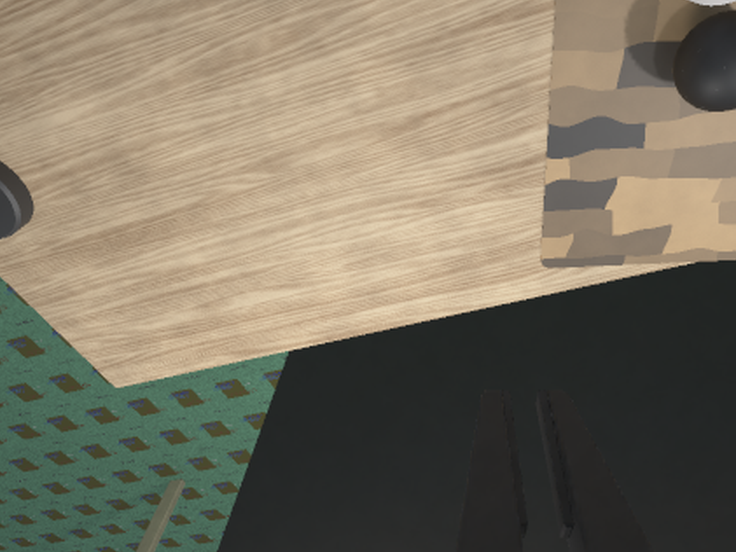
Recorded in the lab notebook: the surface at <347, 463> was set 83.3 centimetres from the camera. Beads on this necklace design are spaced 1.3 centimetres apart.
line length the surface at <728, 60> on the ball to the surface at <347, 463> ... 74.7 centimetres
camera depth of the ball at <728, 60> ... 29.8 centimetres
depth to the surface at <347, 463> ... 83.3 centimetres
